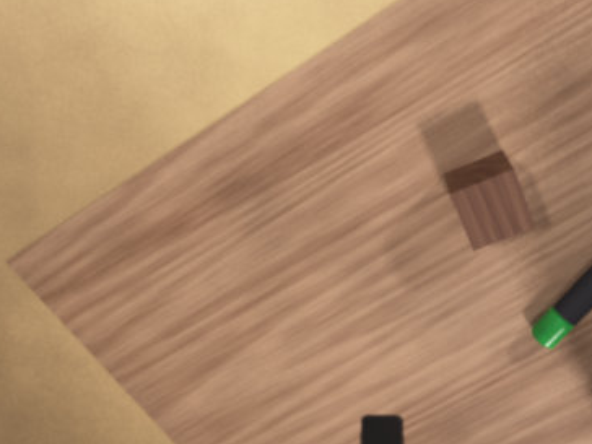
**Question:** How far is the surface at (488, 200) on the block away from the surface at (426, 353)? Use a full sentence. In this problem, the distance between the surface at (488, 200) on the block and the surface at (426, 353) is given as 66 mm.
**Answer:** Measured in 3D, the distance from the surface at (488, 200) on the block to the surface at (426, 353) is 66 mm.

